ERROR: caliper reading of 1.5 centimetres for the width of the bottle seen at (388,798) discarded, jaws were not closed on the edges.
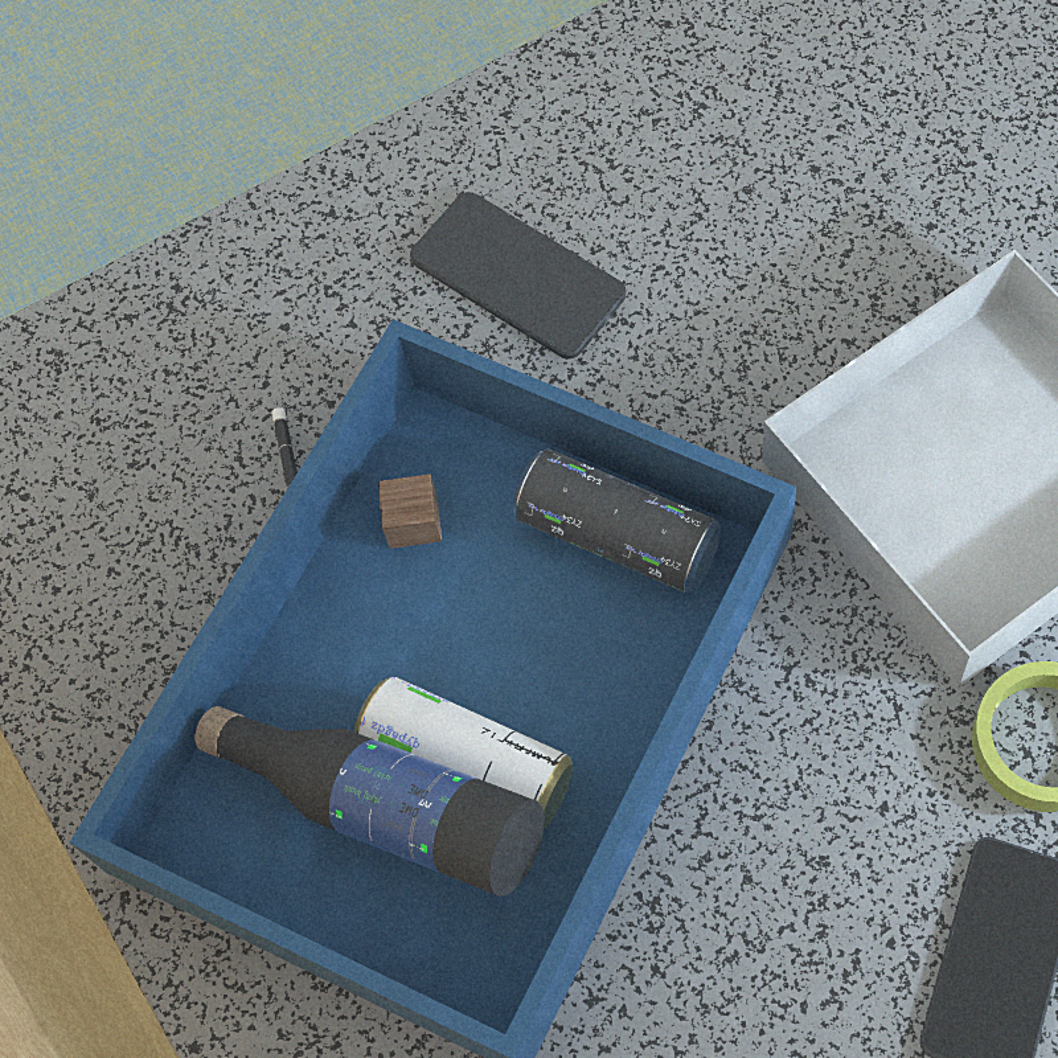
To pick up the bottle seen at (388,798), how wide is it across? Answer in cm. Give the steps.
Depth ≈ 113.2 cm
Edge pixels: (349, 834), (385, 743)
Apparent size = sqrt((385 - 349)^2 + (834 - 743)^2) = 98 px
Focal length ≈ 1870 px
Real size = depth * apparent size / focal length = 113.2 * 98 / 1870 = 5.9 cm
